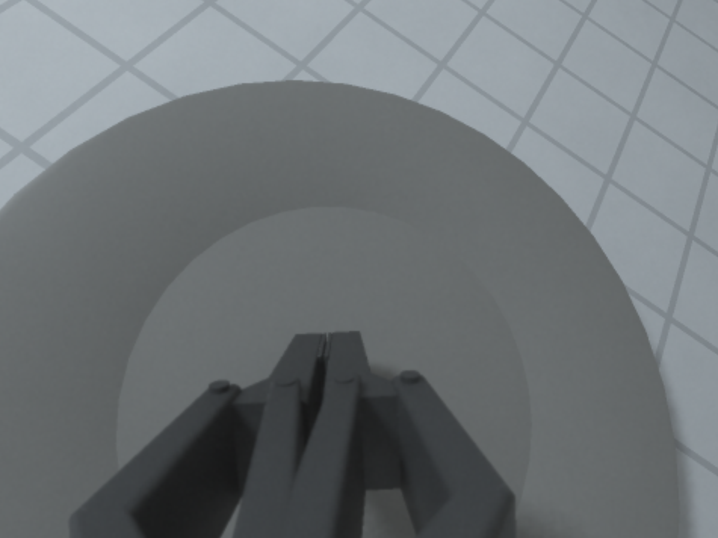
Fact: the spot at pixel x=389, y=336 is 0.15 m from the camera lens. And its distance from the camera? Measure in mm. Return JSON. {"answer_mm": 150}
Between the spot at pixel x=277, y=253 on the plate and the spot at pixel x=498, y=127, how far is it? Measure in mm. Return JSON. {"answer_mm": 129}
